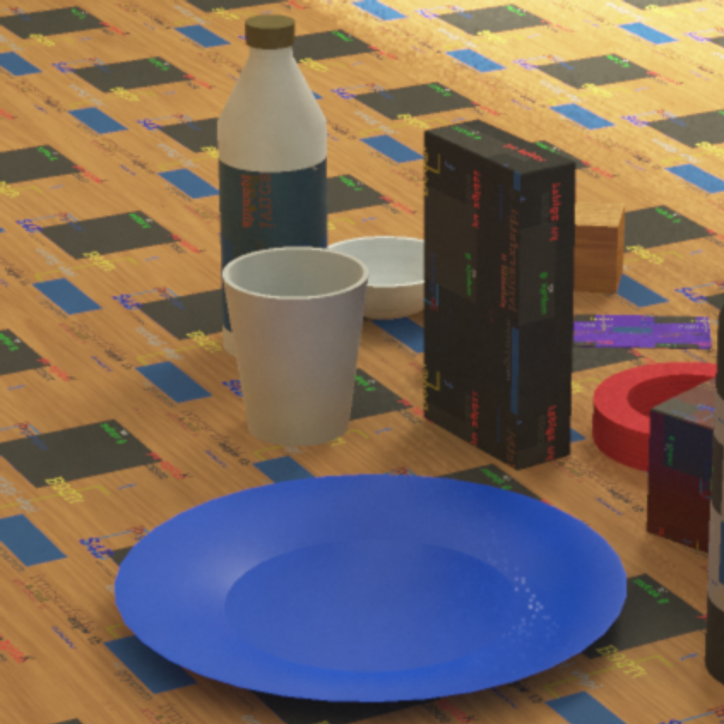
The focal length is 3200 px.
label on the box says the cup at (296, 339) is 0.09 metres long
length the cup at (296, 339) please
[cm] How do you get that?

True size = 9.0 cm, as given
So the length is 9.0 cm.
